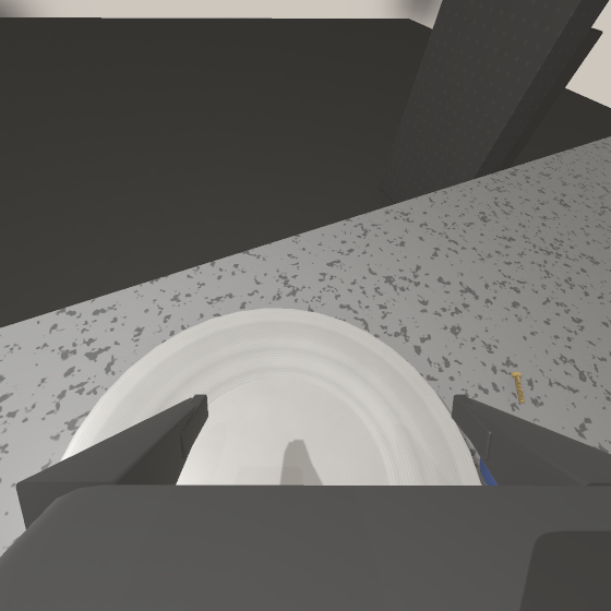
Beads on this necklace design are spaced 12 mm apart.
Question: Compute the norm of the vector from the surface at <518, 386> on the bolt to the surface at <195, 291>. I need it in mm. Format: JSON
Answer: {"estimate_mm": 289}

